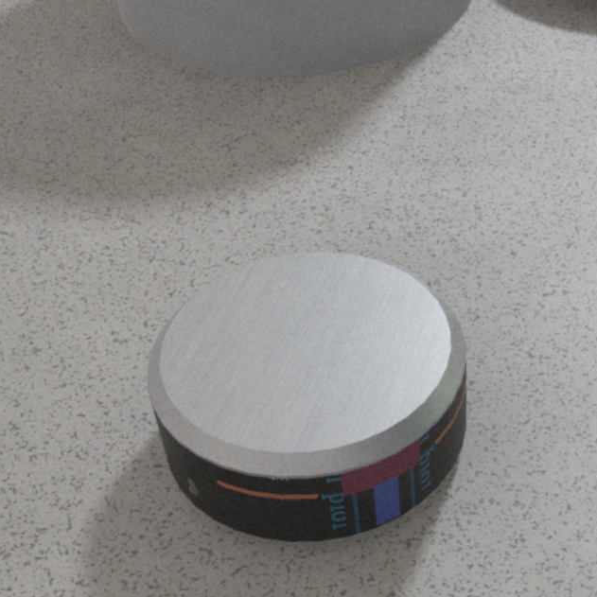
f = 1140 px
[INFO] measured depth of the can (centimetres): 28.7
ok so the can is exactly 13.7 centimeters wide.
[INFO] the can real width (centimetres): 13.7
